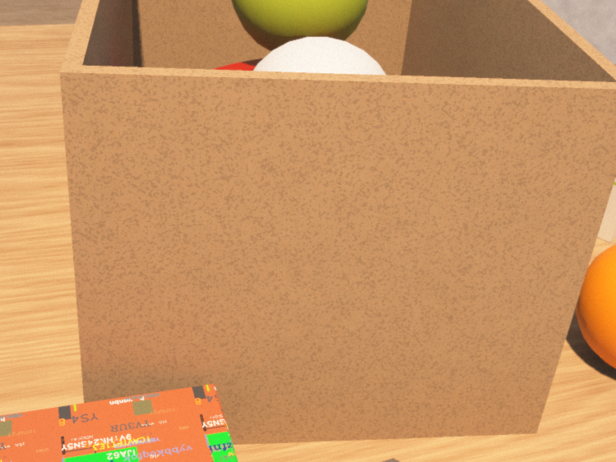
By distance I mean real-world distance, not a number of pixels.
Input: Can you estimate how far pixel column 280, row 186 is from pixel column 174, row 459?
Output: 10.6cm
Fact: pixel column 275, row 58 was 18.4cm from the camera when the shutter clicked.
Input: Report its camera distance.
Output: 18.4cm
